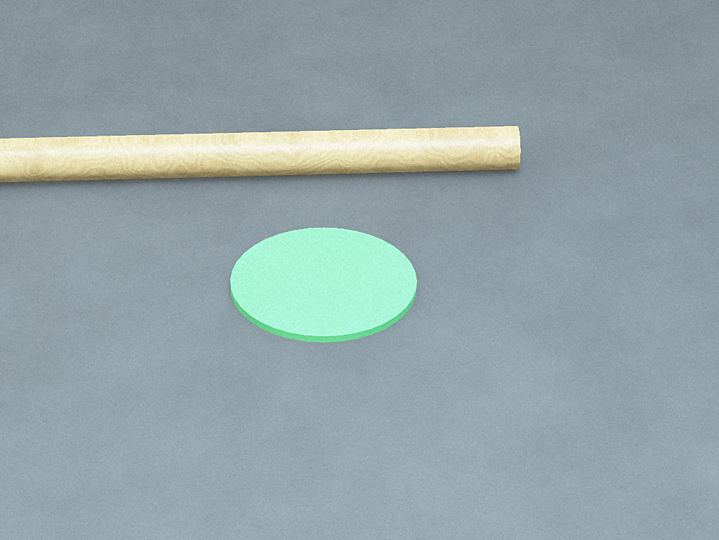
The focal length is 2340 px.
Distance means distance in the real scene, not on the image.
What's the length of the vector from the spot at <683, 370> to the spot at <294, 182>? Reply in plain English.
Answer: As the crow flies, the spot at <683, 370> to the spot at <294, 182> is 10.5 in.
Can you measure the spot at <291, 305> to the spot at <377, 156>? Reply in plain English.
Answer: A straight line from the spot at <291, 305> to the spot at <377, 156> would be 5.3 in long.
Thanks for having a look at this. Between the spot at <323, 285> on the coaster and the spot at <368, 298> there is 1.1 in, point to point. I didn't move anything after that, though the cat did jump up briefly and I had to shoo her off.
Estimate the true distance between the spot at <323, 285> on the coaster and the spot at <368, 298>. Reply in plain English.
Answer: Straight-line distance, the spot at <323, 285> on the coaster to the spot at <368, 298>: 1.1 in.
